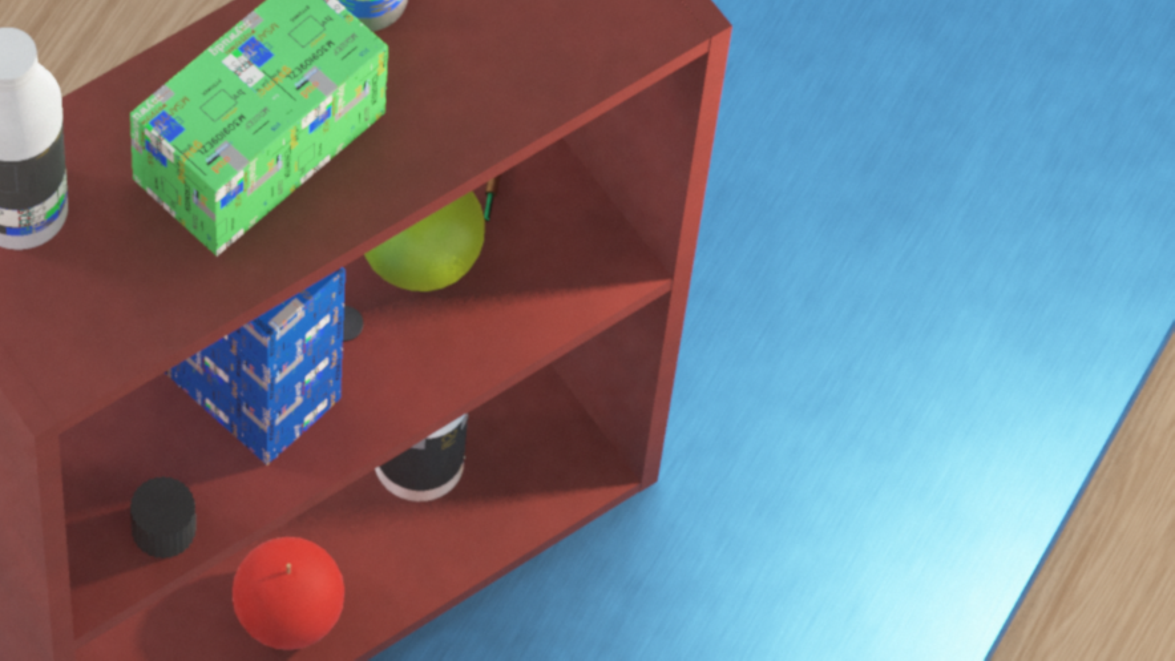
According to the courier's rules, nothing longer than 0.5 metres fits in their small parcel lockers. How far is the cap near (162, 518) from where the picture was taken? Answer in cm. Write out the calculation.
Actual span ≈ 3.6 cm
Edge pixels: (130, 517), (194, 517)
Span in the image = 194 − 130 = 64 px
Focal length ≈ 5050 px
Distance from the camera = focal length × actual span ÷ span in the image = 5050 × 3.6 ÷ 64 = 284.1 cm
